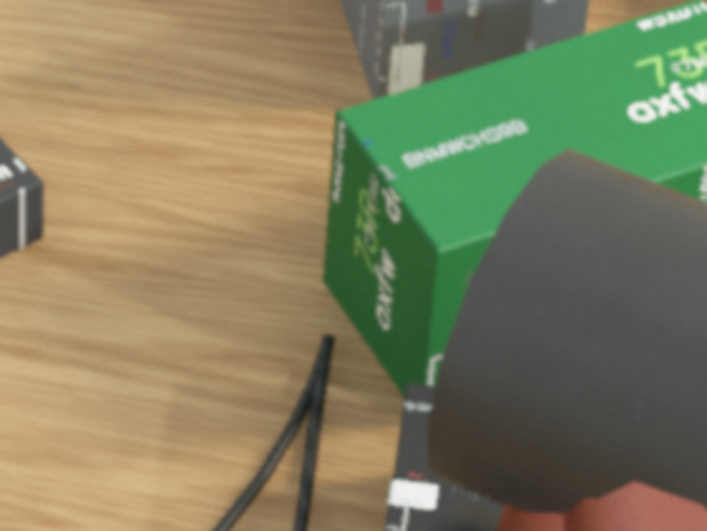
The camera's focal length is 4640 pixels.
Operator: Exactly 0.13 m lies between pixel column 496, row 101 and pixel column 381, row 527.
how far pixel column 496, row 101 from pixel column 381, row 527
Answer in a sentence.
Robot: A straight line from pixel column 496, row 101 to pixel column 381, row 527 would be 0.13 m long.
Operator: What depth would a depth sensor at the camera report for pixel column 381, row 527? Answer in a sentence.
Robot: The depth of pixel column 381, row 527 is 1.334 m.
